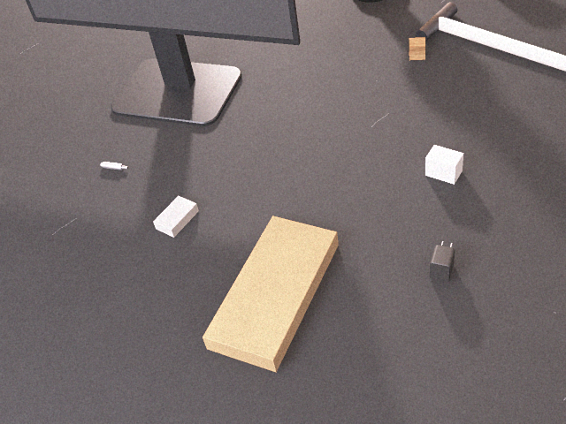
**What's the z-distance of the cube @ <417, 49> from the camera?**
135.4 cm

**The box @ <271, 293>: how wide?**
11 cm

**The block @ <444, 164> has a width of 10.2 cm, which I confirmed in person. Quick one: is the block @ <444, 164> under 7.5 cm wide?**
no

